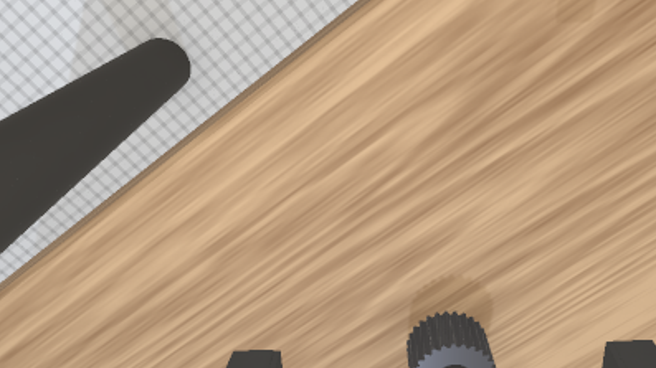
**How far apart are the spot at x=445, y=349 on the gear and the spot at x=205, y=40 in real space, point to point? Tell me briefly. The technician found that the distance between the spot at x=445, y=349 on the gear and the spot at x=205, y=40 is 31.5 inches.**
31.5 inches

